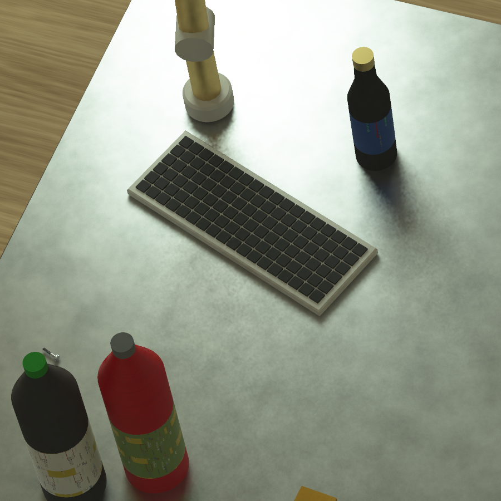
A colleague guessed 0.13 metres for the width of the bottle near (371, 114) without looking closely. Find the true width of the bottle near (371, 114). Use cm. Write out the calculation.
Depth ≈ 417.1 cm
Edge pixels: (349, 111), (390, 105)
Span in the image = sqrt((390 - 349)^2 + (111 - 105)^2) = 41 px
Focal length ≈ 2990 px
Actual span = depth * span in the image / focal length = 417.1 * 41 / 2990 = 5.7 cm
